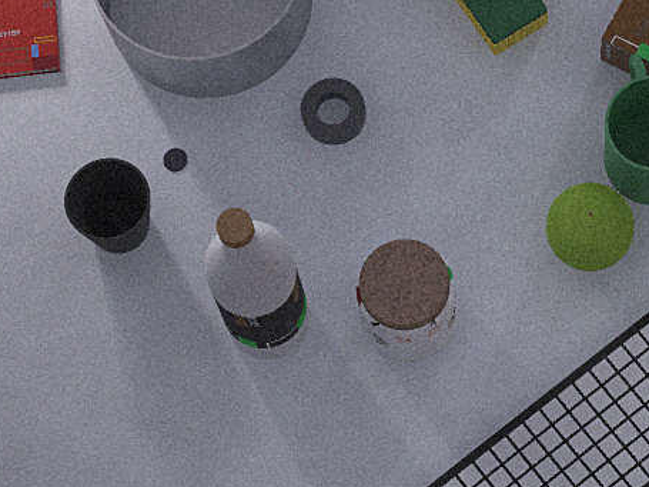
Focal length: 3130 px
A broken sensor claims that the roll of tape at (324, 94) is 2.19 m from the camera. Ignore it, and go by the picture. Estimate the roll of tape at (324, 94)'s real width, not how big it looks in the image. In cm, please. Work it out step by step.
Depth ≈ 290.1 cm
Opposite edges: (302, 119), (364, 103)
Size in the image = √((364 - 302)² + (119 - 103)²) = 64 px
Actual size = depth × size in the image / focal length = 290.1 × 64 / 3130 = 5.9 cm
